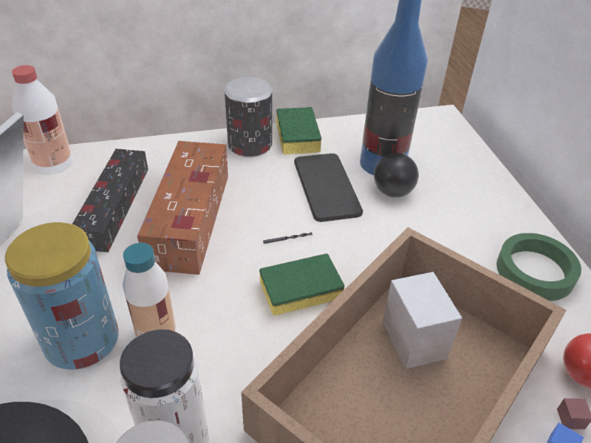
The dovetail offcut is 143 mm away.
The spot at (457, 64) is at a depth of 3021 mm.
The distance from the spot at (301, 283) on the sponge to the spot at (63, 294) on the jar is 276 mm.
